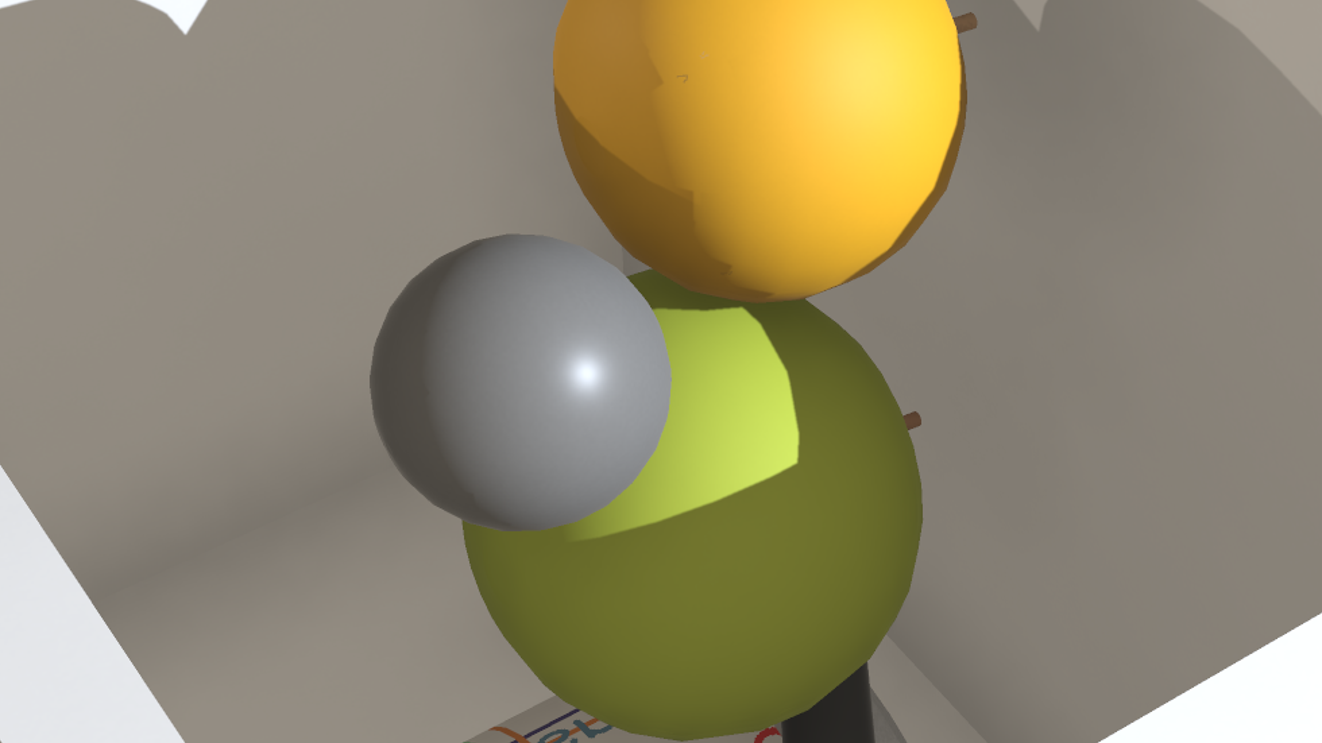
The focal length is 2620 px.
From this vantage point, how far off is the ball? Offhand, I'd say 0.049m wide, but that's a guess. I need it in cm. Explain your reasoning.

Physical size ≈ 3.9 cm
Endpoints: (414, 277), (625, 487)
Apparent size = √((625 − 414)² + (487 − 277)²) = 298 px
Distance = focal length × physical size ÷ apparent size = 2620 × 3.9 ÷ 298 = 34.3 cm
